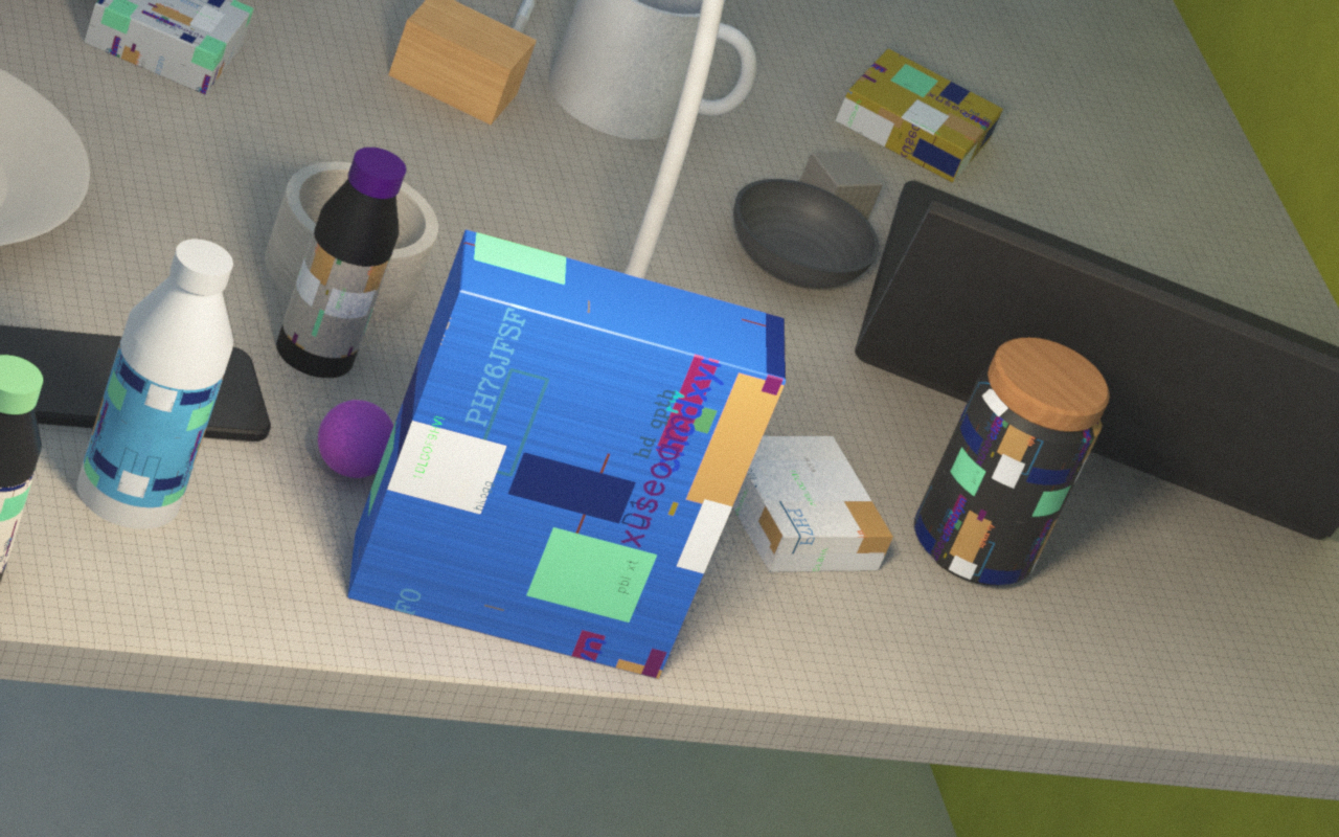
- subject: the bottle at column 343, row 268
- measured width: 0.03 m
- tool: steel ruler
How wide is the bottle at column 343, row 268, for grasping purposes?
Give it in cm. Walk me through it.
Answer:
Physical span ≈ 3.0 cm, as given
No estimate is needed, so the answer is 3.0 cm.
